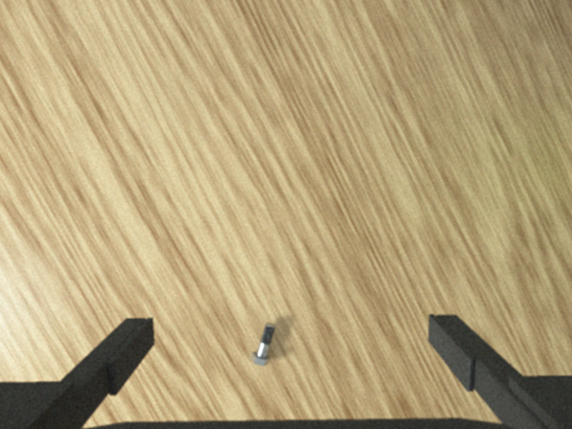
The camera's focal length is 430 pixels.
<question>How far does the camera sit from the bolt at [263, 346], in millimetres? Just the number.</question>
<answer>309</answer>
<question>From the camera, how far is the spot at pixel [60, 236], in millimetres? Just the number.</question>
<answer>316</answer>
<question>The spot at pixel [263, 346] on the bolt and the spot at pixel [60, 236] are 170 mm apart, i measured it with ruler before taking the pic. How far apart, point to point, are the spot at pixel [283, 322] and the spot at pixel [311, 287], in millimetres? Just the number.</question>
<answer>34</answer>
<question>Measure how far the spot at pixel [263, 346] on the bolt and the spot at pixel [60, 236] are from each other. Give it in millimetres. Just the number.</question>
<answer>170</answer>
